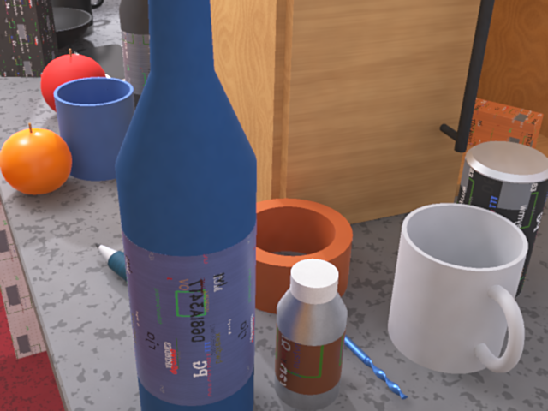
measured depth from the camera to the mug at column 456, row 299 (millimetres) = 460
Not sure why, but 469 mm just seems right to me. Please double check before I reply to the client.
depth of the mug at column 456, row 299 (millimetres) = 460
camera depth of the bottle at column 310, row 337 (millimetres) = 427
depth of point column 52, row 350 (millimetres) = 503
